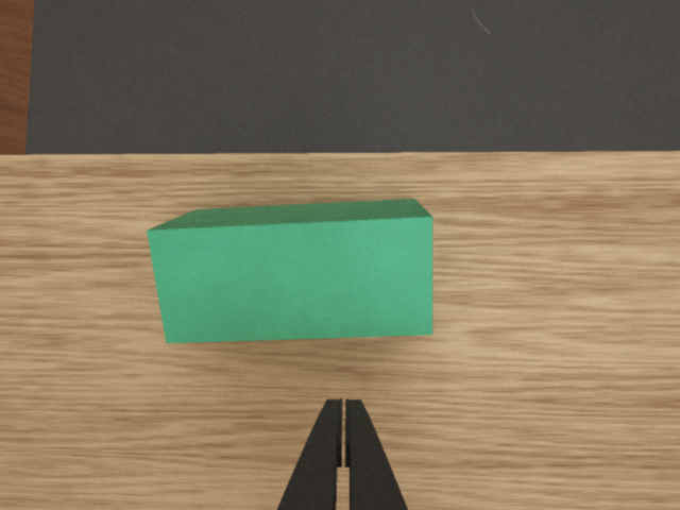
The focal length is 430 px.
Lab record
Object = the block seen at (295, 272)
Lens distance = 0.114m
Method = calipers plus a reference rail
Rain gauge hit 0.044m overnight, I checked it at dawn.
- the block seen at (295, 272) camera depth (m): 0.114
